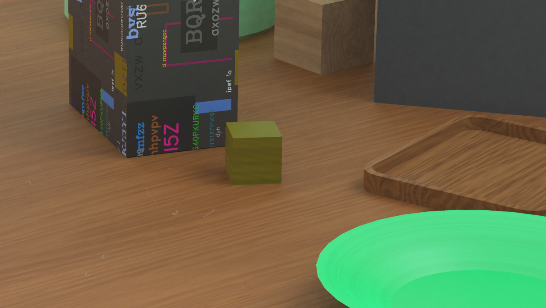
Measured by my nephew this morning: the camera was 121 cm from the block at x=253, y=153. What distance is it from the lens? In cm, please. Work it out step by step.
Depth ≈ 121.0 cm, as given
So the depth is 121.0 cm.
